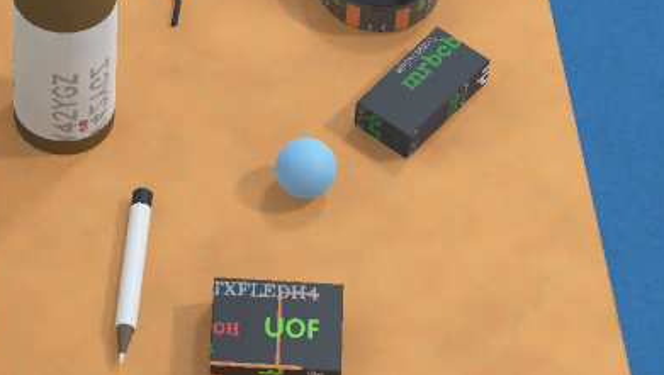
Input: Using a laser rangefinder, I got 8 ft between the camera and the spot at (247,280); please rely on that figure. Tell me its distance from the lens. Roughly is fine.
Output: Using the given value, 8 ft.
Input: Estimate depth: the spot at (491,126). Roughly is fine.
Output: That's 8 ft.
